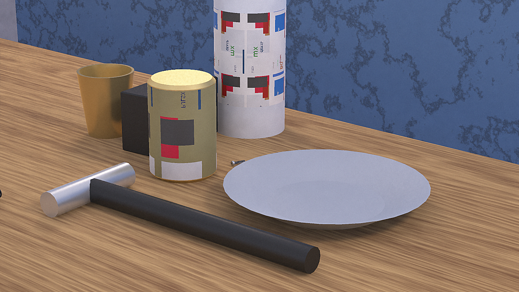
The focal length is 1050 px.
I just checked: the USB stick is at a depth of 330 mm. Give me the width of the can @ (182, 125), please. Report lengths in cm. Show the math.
Depth ≈ 112.7 cm
Edges: (148, 126), (216, 126)
Size in pixels = 216 − 148 = 68 px
Real size = depth × size in pixels / focal length = 112.7 × 68 / 1050 = 7.3 cm
